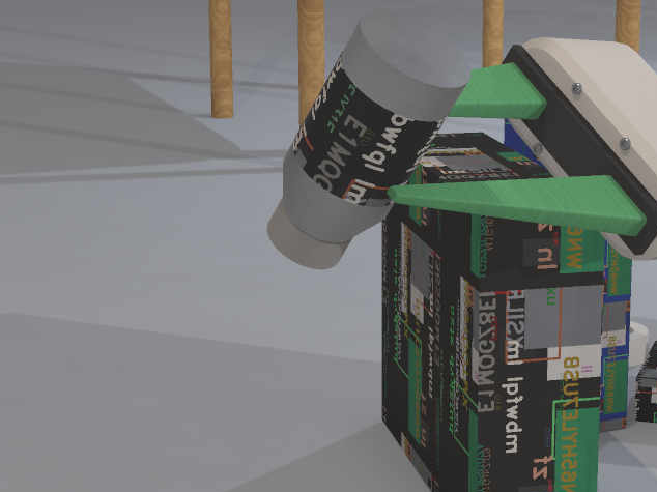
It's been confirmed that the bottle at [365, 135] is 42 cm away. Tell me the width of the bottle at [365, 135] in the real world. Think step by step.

Depth ~ 42.0 cm (from the question)
Edges: (309, 113), (412, 172)
Apparent span = sqrt((412 - 309)**2 + (172 - 113)**2) = 119 px
Focal length ~ 1640 px
Actual span = depth * apparent span / focal length = 42.0 * 119 / 1640 = 3.0 cm
